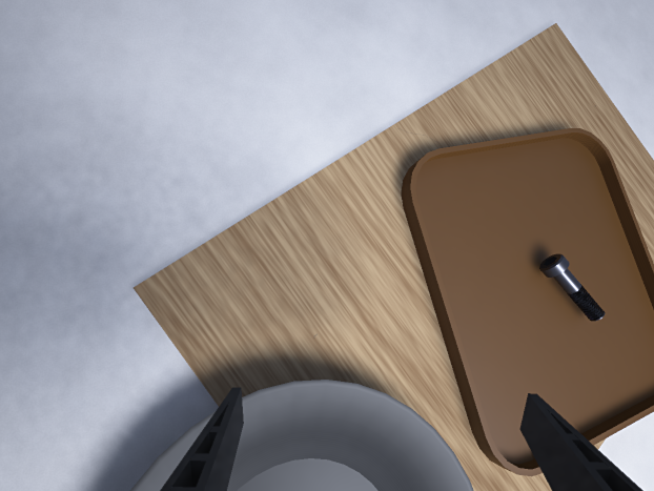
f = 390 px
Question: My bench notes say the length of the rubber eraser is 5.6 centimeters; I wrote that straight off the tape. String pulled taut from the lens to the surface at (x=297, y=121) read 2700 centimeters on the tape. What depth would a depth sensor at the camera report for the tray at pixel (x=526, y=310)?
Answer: 28.6 centimeters

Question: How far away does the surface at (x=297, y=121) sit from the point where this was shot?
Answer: It looks closer to 26.7 centimeters, so I'd double-check that 2700 centimeters.

